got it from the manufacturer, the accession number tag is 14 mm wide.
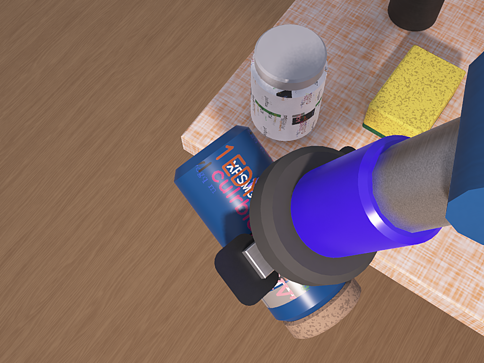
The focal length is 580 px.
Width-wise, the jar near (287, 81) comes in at 64 mm.
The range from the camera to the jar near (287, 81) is 480 mm.
